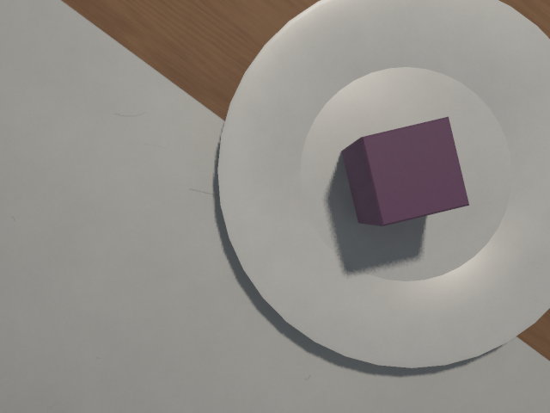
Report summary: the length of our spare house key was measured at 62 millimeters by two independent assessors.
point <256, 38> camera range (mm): 298
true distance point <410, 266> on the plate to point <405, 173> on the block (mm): 82
